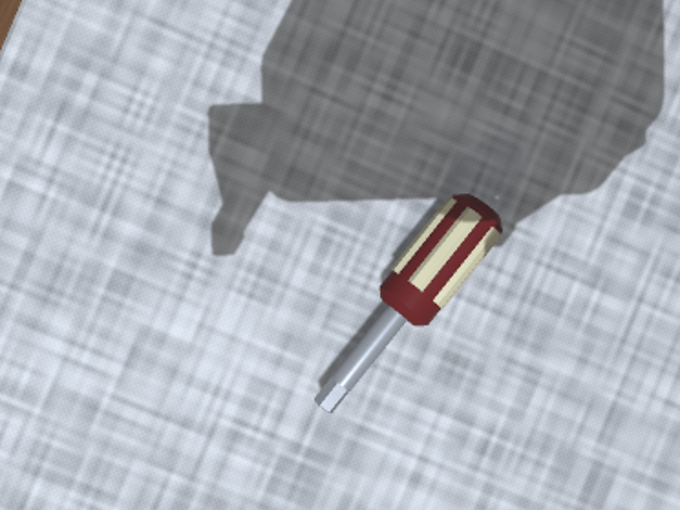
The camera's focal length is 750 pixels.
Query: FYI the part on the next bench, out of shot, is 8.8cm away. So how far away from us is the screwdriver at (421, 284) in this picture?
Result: 24.9cm
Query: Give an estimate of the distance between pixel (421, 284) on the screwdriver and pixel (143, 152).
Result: 10.3cm
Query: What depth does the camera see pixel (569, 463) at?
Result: 28.7cm
